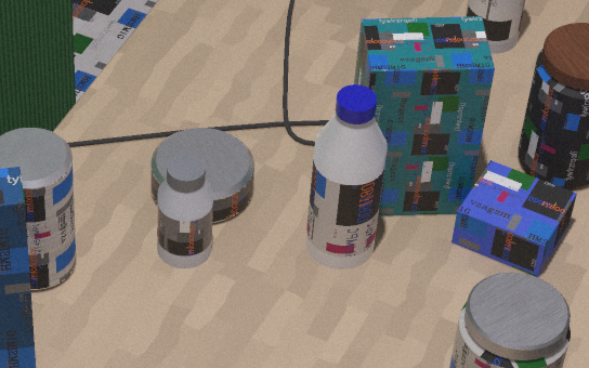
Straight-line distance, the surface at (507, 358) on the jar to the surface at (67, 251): 0.36 m.
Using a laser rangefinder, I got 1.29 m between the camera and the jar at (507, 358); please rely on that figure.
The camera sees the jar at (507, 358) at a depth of 1.29 m.
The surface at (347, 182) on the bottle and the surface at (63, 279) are 0.24 m apart.
